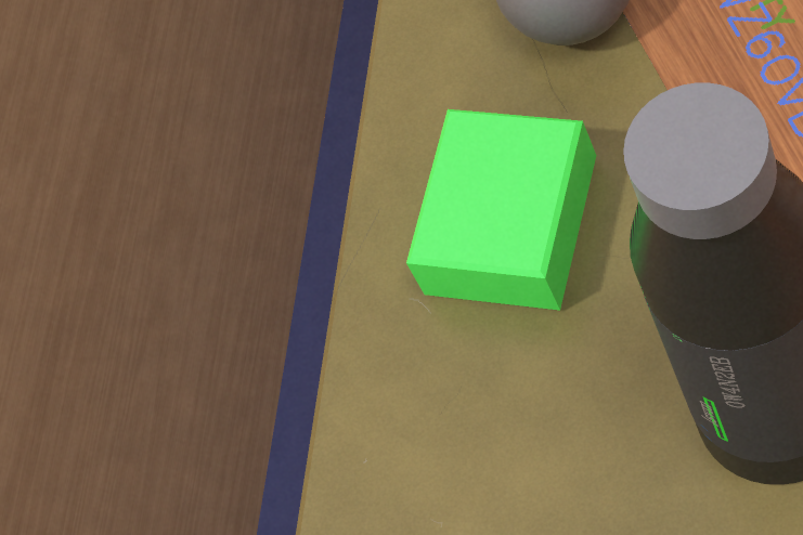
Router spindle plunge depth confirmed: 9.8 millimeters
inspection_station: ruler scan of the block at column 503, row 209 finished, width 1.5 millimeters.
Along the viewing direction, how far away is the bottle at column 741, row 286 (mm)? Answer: Roughly 510 millimeters from the viewpoint.
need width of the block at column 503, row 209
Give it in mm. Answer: That 1.5 millimeters doesn't fit this picture. I'd estimate 42 millimeters.
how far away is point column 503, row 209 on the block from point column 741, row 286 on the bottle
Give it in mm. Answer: roughly 130 millimeters
